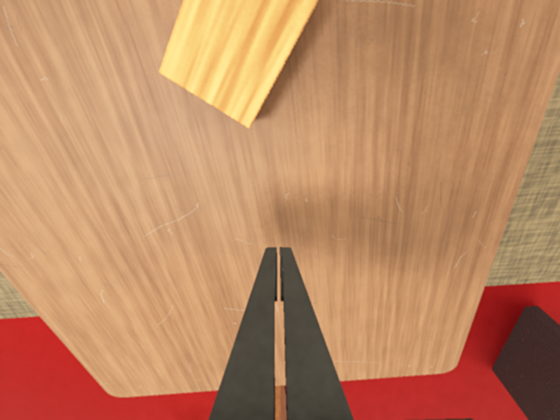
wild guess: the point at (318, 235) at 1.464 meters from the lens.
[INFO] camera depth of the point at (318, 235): 0.202 meters.
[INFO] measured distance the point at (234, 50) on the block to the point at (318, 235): 0.14 meters.
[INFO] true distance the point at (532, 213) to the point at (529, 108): 0.087 meters.
